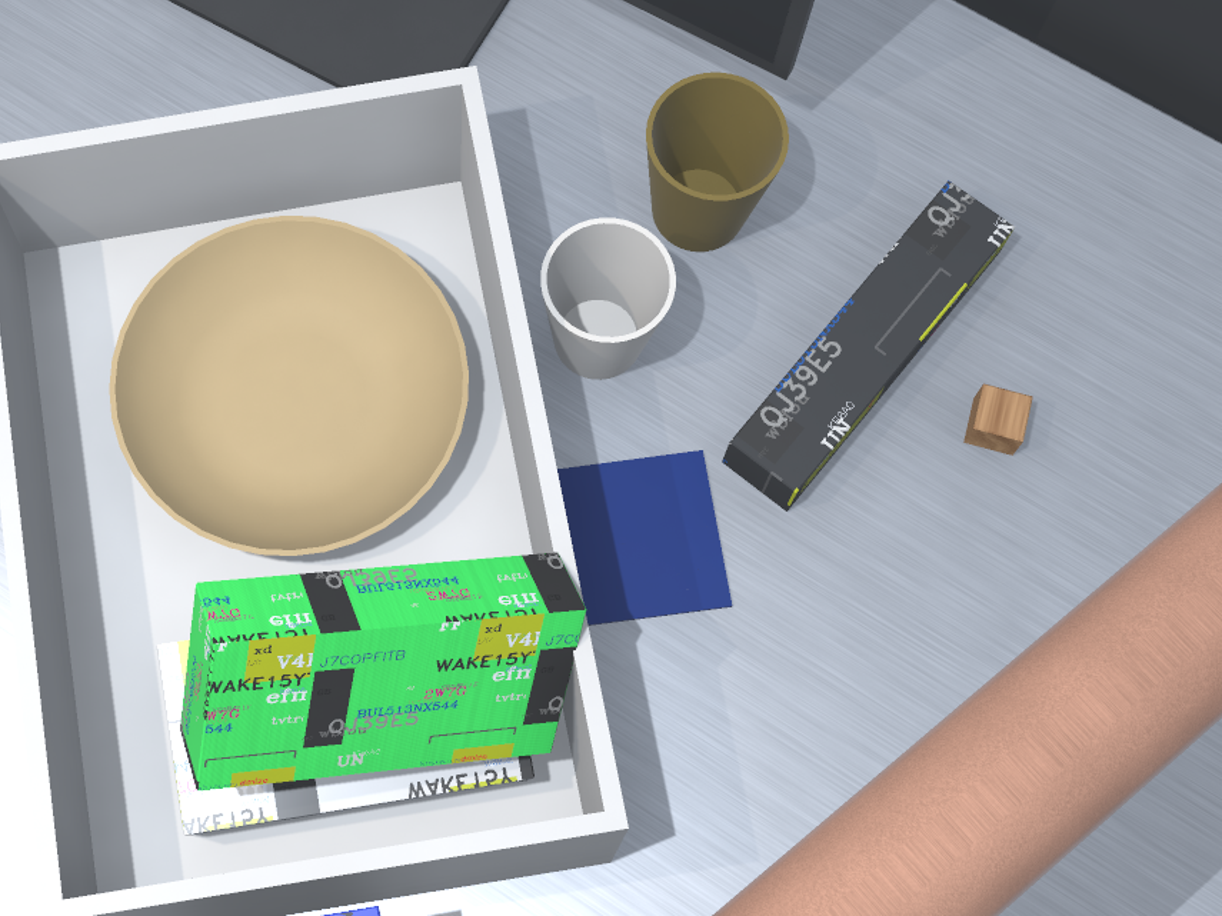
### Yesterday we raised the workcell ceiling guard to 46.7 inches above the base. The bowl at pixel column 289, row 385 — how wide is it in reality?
About 7.3 inches

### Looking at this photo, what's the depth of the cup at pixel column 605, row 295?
About 46.7 inches

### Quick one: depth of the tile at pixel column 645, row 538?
About 45.2 inches

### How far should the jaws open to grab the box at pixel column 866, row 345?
About 1.7 inches

